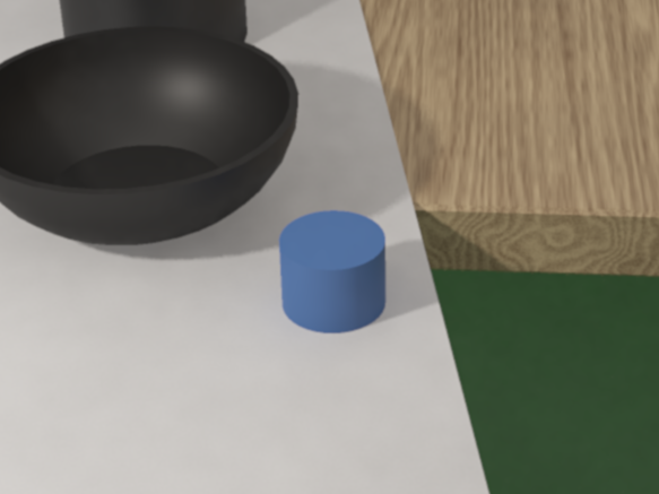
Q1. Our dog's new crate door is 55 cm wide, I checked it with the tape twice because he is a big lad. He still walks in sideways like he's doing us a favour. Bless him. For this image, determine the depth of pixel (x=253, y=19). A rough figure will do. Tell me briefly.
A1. About 68 cm from the camera.

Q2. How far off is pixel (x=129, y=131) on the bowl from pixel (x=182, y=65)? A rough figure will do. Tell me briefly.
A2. I'd say 3 cm.

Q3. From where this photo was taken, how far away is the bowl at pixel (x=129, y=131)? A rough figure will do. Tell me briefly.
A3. The depth is 59 cm.

